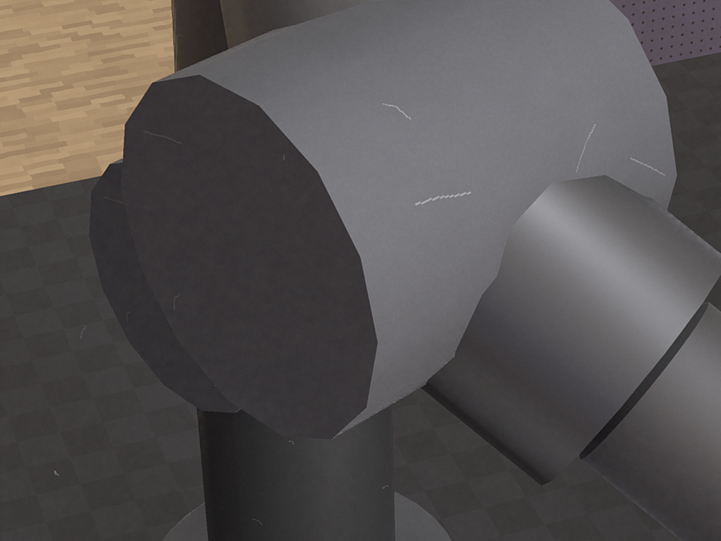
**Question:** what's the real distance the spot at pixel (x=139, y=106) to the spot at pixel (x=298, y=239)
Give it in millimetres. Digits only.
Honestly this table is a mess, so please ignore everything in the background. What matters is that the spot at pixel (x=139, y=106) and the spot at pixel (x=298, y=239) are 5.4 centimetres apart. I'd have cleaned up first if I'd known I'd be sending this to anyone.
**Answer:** 54

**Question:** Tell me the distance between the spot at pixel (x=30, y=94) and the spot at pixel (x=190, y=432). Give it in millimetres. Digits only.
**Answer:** 2222

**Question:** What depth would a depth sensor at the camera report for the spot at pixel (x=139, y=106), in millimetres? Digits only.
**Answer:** 481

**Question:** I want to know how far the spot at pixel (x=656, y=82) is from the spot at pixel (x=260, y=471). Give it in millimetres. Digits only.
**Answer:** 275

